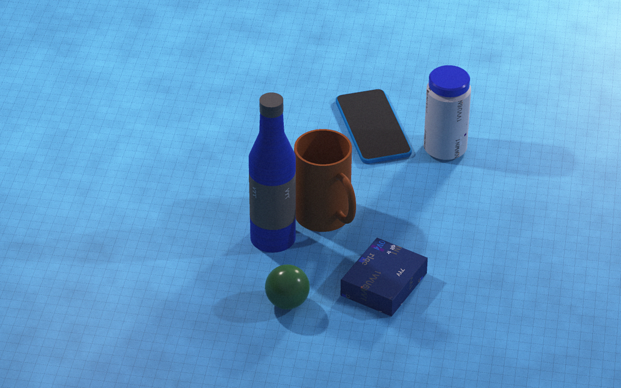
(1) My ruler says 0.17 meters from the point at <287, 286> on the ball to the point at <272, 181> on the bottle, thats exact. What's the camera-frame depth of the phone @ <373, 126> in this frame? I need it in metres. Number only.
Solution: 3.44
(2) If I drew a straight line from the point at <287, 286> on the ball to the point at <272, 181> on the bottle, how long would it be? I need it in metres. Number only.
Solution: 0.17
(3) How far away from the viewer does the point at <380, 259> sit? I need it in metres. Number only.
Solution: 3.16
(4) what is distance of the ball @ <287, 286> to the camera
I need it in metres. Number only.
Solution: 3.07
